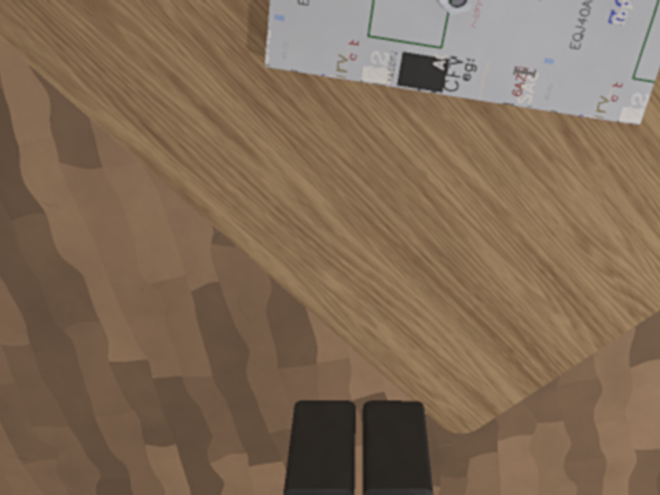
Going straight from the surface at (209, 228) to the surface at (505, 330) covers 8 inches.
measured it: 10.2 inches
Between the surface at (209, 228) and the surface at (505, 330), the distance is 10.2 inches.
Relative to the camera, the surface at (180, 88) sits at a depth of 20.4 inches.
